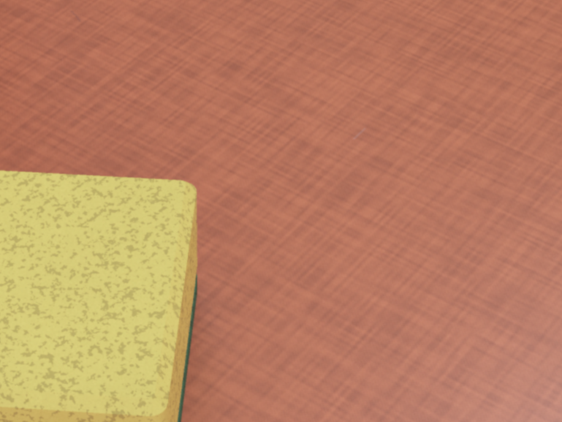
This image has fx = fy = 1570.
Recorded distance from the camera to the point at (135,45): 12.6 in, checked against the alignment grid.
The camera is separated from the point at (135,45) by 12.6 in.
